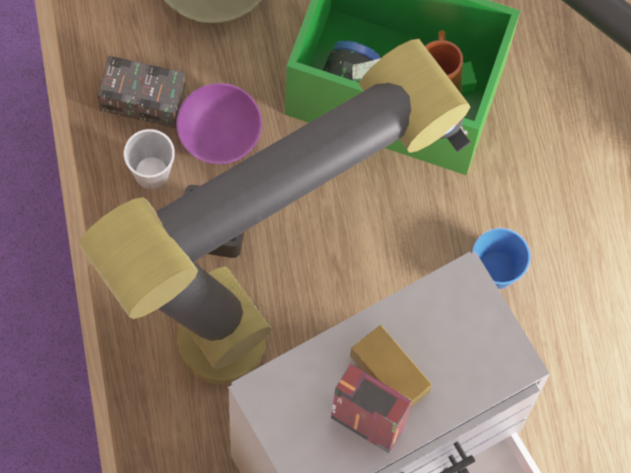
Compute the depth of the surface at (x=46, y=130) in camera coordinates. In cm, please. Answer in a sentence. Along the camera's viewing axis, the surface at (x=46, y=130) is 482 centimetres out.
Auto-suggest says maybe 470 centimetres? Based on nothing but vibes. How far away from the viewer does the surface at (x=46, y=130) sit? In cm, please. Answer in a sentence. Relative to the camera, the surface at (x=46, y=130) sits at a depth of 482 centimetres.
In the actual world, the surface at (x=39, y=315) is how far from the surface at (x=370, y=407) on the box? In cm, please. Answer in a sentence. The Euclidean distance from the surface at (x=370, y=407) on the box to the surface at (x=39, y=315) measures 171 centimetres.
